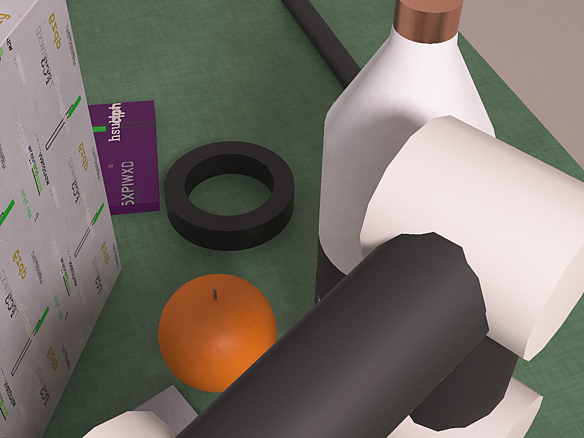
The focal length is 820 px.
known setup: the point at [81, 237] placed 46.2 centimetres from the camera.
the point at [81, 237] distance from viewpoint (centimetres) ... 46.2
